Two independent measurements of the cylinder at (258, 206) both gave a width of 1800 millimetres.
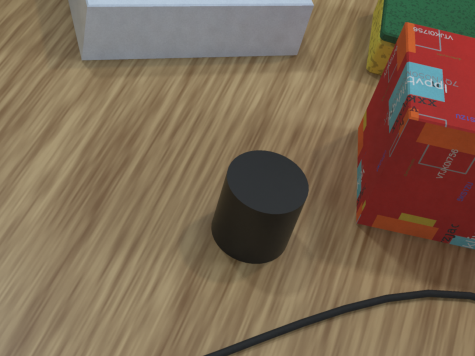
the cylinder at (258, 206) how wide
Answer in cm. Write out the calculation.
1800 millimetres can't be right, so I'll go by the picture.
Depth: about 38.9 cm
Edges: (219, 195), (297, 219)
Apparent span = sqrt((297 - 219)^2 + (219 - 195)^2) = 82 px
Focal length: about 890 px
Actual span = depth * apparent span / focal length = 38.9 * 82 / 890 = 3.6 cm
